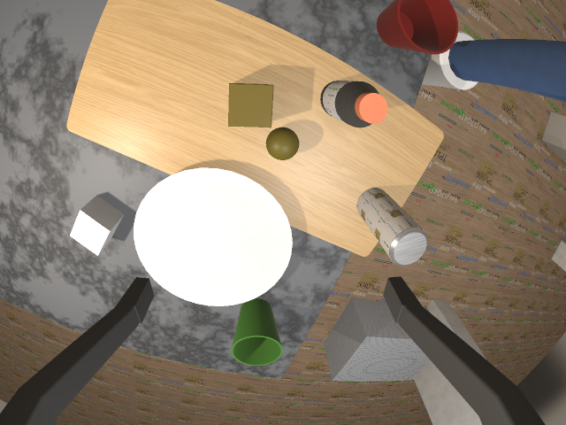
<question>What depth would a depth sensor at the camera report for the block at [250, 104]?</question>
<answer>12.4 inches</answer>
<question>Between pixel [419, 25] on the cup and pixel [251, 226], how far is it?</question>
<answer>15.1 inches</answer>
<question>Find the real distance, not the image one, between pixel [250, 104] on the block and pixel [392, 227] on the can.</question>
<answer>8.6 inches</answer>
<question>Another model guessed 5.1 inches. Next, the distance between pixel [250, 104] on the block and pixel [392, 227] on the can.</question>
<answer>8.6 inches</answer>
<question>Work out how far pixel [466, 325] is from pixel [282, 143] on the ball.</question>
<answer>86.7 inches</answer>
